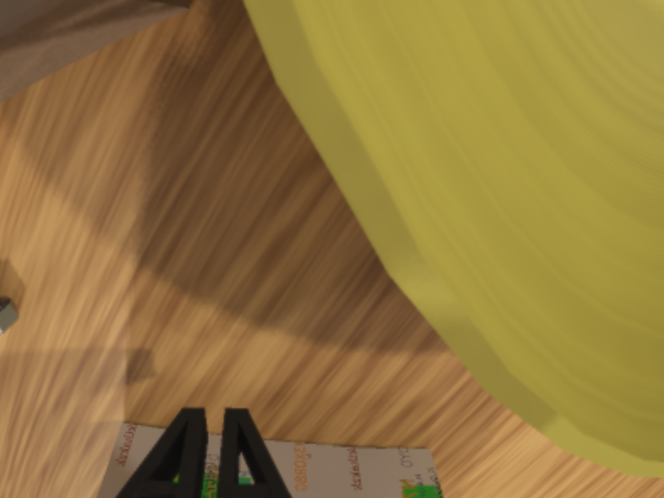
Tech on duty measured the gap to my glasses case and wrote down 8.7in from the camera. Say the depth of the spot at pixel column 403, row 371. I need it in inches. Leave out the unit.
4.6

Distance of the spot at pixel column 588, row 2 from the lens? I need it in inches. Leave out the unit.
3.1

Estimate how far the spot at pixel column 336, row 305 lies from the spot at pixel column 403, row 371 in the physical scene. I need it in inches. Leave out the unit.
1

